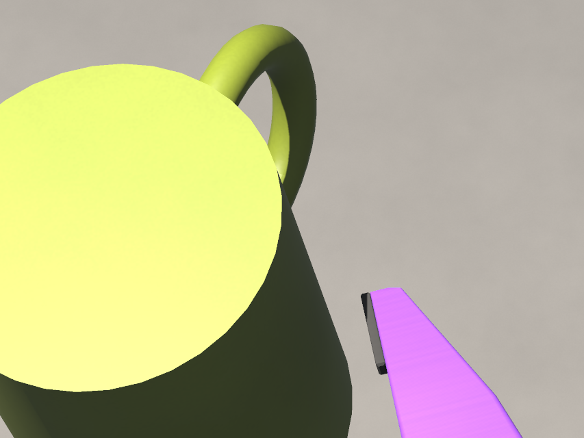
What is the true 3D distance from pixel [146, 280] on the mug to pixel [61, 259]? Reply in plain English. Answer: Somewhere around 19 mm.
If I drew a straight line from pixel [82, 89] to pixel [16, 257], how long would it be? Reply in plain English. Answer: 39 mm
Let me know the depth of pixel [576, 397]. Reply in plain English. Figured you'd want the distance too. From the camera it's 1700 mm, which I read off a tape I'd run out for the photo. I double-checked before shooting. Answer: 1700 mm, as you mentioned.
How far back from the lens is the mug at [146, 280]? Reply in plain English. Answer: The camera is 564 mm from the mug at [146, 280].
